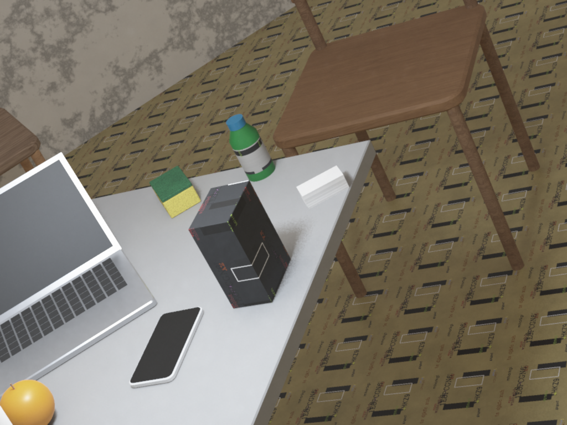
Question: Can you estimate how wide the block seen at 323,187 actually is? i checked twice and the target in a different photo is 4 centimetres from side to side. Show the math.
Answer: Depth: about 191.0 cm
Endpoints: (317, 176), (328, 198)
Apparent size = sqrt((328 - 317)^2 + (198 - 176)^2) = 25 px
Focal length: about 1240 px
Actual size = depth * apparent size / focal length = 191.0 * 25 / 1240 = 3.9 cm
